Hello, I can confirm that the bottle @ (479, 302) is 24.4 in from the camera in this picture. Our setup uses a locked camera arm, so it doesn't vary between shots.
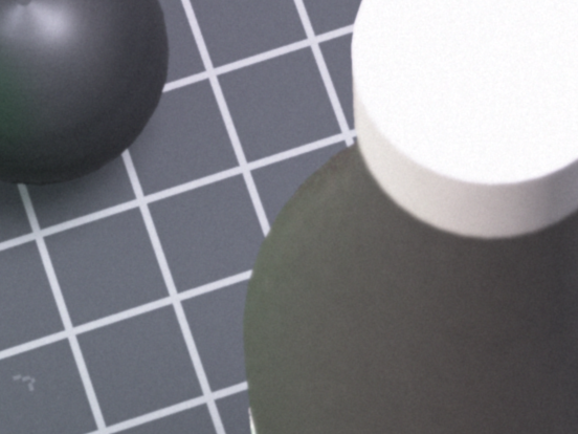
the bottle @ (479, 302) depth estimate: 24.4 in
